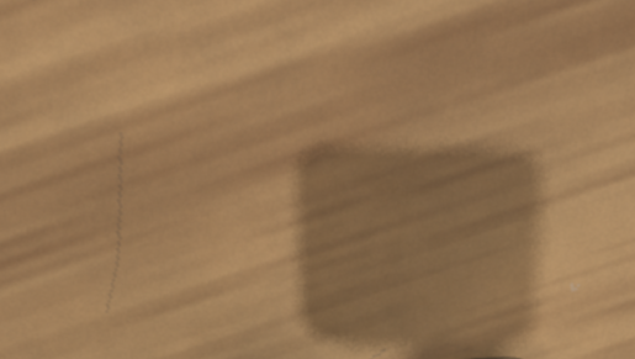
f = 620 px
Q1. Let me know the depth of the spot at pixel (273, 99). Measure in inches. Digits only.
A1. 4.2

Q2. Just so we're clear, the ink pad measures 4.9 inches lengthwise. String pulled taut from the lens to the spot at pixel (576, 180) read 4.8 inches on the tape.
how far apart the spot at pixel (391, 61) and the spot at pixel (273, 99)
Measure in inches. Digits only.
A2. 0.9

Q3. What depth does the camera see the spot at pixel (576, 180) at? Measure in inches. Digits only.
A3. 4.8

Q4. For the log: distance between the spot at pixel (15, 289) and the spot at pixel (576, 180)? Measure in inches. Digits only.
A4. 4.2

